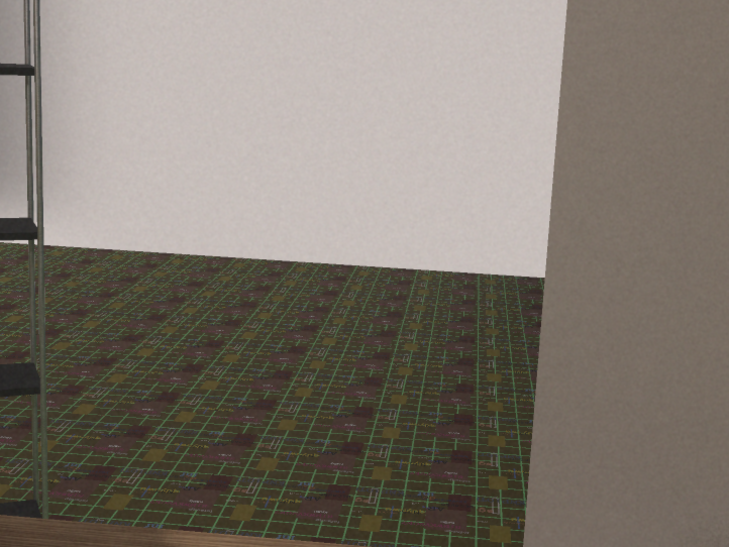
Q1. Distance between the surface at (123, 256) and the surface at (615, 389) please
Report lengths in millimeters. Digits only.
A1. 4675

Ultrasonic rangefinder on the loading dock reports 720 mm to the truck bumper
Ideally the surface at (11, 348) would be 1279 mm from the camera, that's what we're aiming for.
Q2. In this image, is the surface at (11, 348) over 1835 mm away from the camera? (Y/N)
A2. Y.

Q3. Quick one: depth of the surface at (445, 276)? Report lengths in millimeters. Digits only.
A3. 4844

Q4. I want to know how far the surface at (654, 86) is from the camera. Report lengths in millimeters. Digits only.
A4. 385

